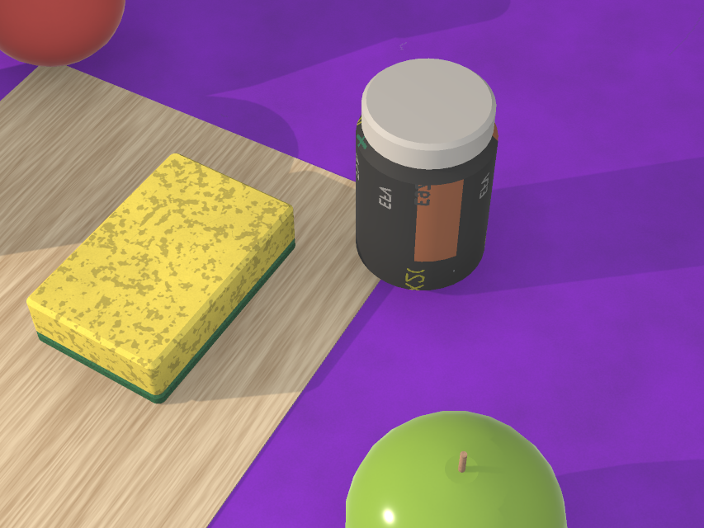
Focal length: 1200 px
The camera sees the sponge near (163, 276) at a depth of 536 mm.
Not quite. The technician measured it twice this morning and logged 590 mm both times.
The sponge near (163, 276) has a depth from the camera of 590 mm.
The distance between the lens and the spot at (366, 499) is 472 mm.
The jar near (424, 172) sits 557 mm from the camera.
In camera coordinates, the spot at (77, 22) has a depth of 690 mm.
